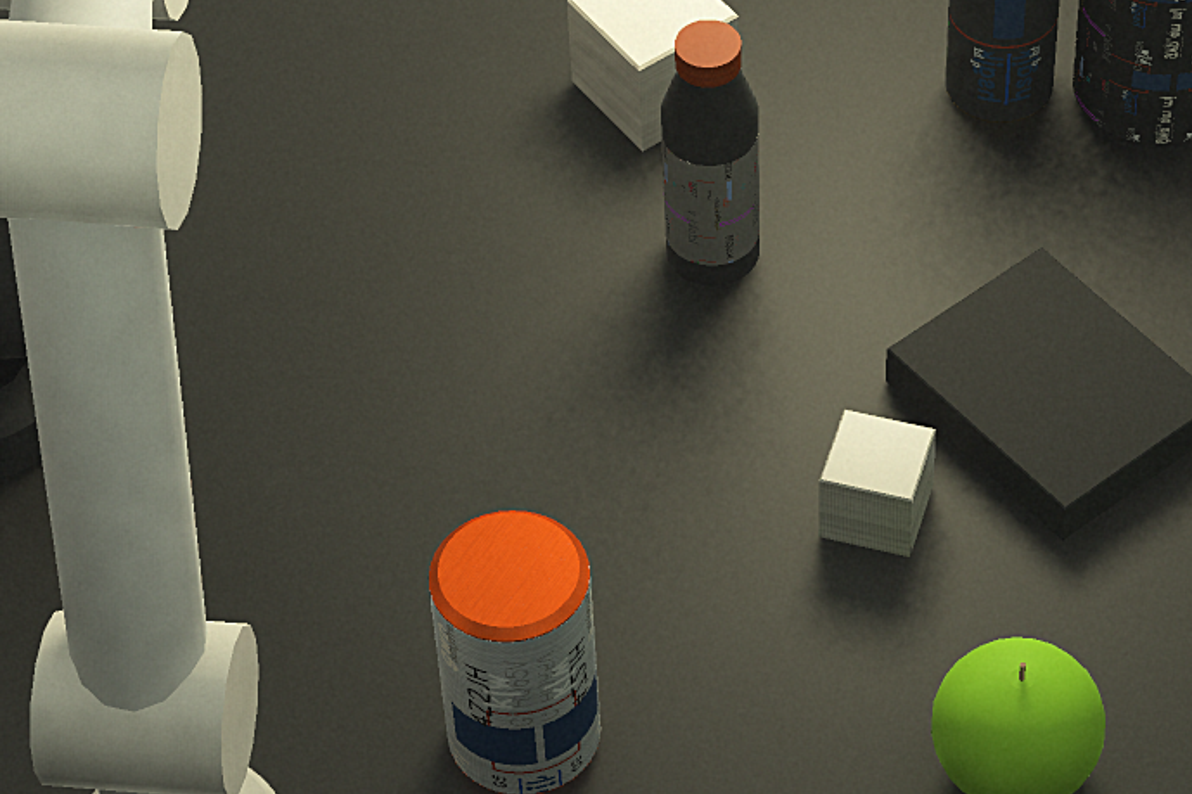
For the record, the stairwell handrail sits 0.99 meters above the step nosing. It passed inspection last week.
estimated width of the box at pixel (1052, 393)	0.12 meters.
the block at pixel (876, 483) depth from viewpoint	1.7 meters.
